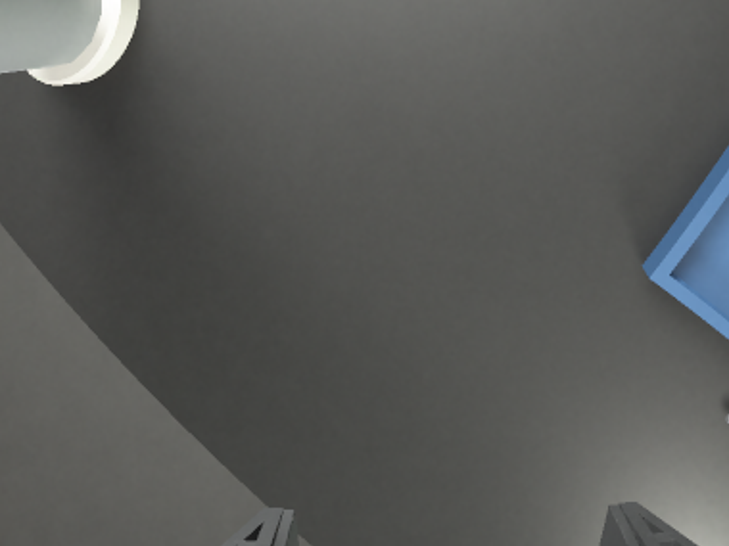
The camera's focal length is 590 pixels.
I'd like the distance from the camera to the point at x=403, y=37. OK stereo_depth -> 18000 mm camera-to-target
It looks closer to 266 mm, so I'd double-check that 18000 mm.

